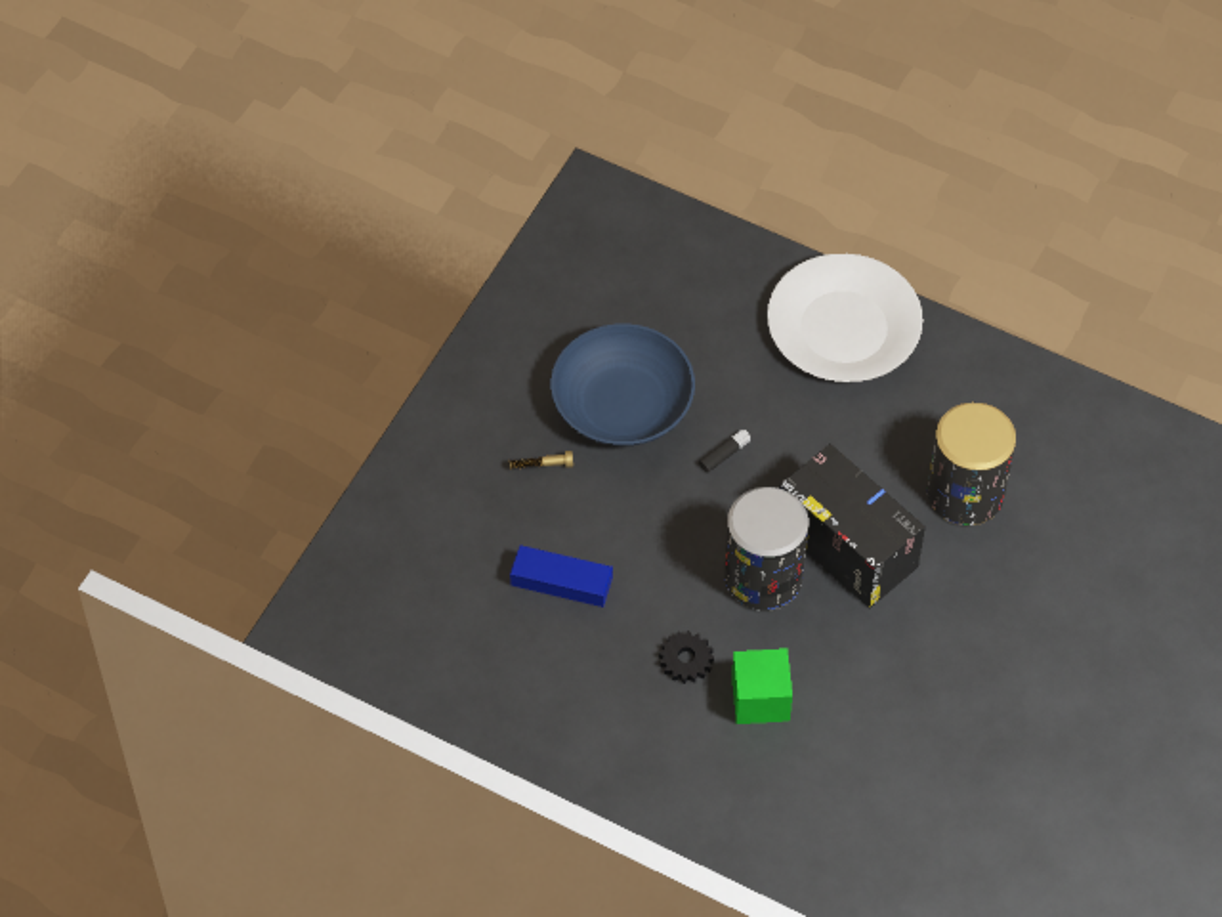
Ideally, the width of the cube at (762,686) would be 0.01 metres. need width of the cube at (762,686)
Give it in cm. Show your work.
Distance ≈ 296.5 cm
Edge pixels: (734, 688), (789, 684)
Size in pixels = sqrt((789 - 734)^2 + (688 - 684)^2) = 55 px
Focal length ≈ 3260 px
Real size = distance * size in pixels / focal length = 296.5 * 55 / 3260 = 5.0 cm
